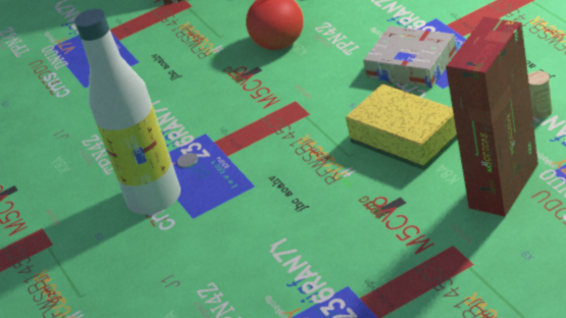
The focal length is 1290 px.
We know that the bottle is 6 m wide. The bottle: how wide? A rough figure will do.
That 6 m doesn't fit this picture. I'd estimate 6 centimeters.
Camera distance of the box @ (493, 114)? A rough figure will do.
Approximately 117 centimeters
